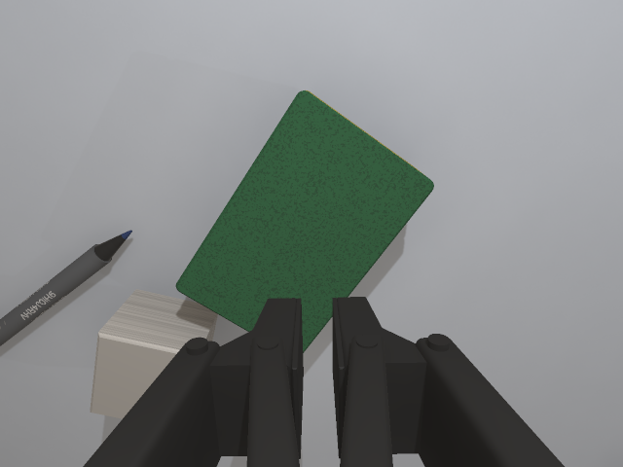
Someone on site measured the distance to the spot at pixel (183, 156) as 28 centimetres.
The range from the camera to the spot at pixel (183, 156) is 28 centimetres.
